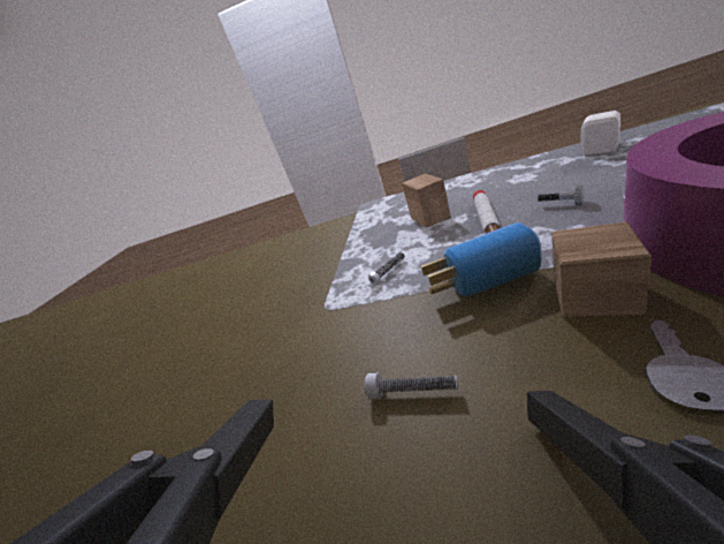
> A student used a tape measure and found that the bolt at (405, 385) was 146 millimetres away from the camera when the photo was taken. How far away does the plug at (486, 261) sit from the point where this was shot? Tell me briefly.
The depth of the plug at (486, 261) is 180 millimetres.
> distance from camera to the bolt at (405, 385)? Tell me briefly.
The bolt at (405, 385) sits 146 millimetres from the camera.
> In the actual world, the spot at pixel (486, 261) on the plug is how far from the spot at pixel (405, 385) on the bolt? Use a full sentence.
The 3D distance between the spot at pixel (486, 261) on the plug and the spot at pixel (405, 385) on the bolt comes to 81 millimetres.
